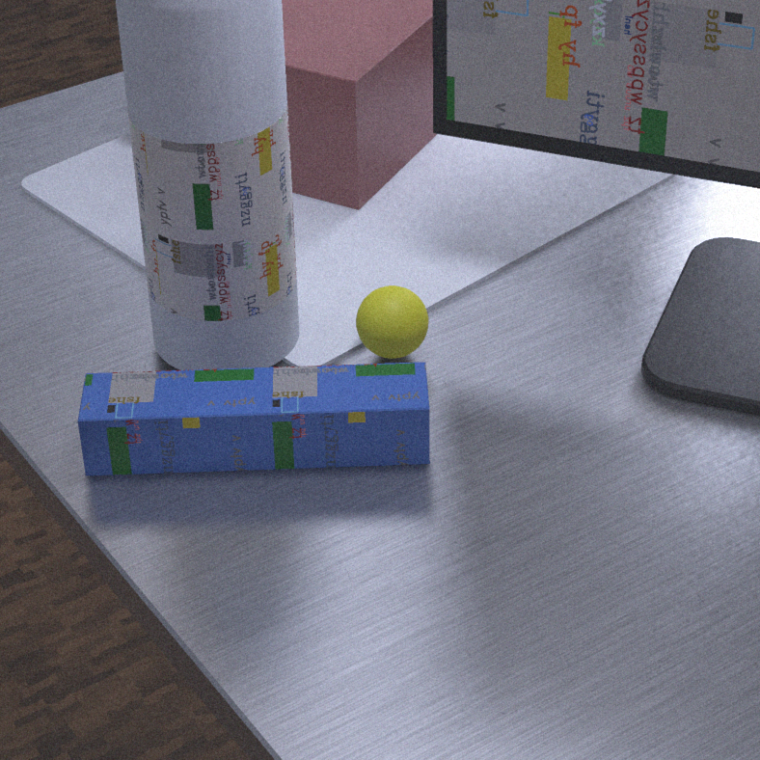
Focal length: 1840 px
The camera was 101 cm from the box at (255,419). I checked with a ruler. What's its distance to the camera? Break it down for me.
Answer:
Depth ≈ 101.0 cm (as stated)
So the depth is 101.0 cm.
